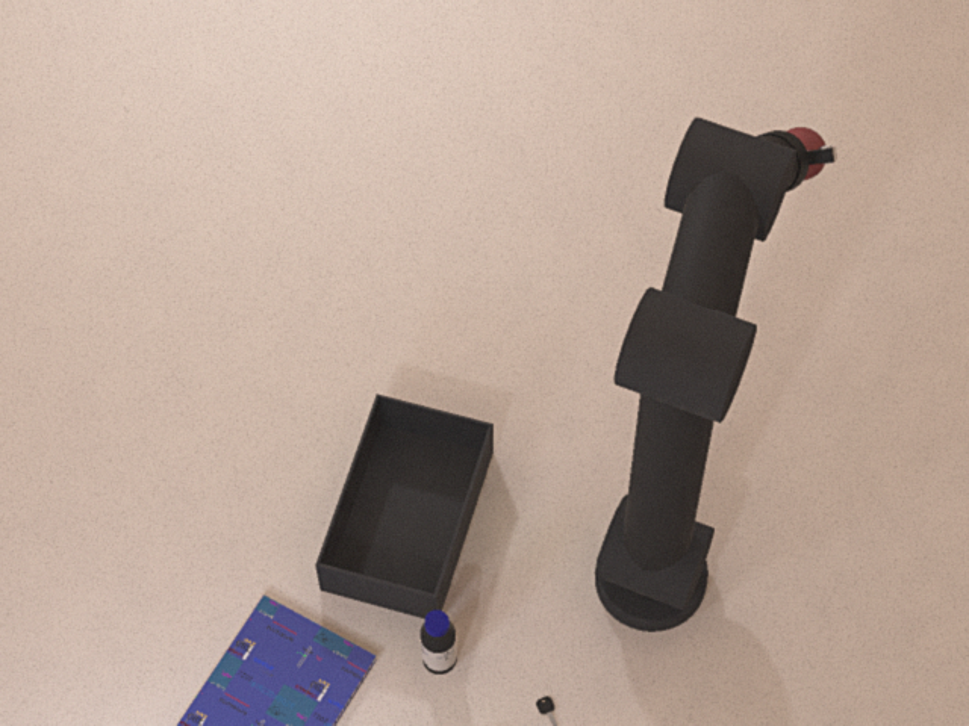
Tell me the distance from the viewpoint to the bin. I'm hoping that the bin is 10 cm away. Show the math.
True size ≈ 17.0 cm
Edges: (344, 487), (467, 527)
Apparent size = √((467 - 344)² + (527 - 487)²) = 129 px
Focal length ≈ 2170 px
Distance from the camera = focal length · true size / apparent size = 2170 · 17.0 / 129 = 286.0 cm
